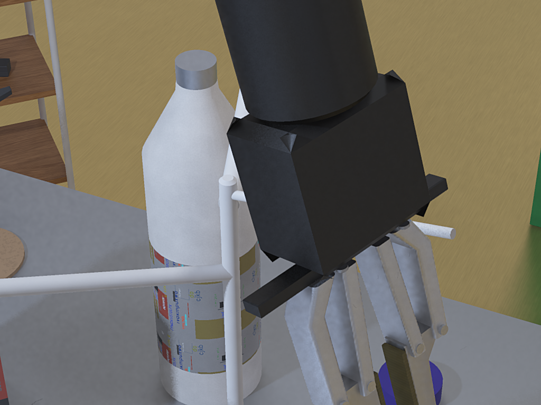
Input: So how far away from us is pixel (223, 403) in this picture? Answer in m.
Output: 1.048
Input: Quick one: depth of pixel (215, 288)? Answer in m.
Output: 0.971
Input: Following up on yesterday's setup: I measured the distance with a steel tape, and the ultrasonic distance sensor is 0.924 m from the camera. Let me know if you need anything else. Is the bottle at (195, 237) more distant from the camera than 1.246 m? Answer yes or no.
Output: No.
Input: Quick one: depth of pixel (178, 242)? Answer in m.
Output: 0.946
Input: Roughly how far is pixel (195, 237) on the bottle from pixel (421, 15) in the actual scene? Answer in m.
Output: 2.726
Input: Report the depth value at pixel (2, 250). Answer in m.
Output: 1.213
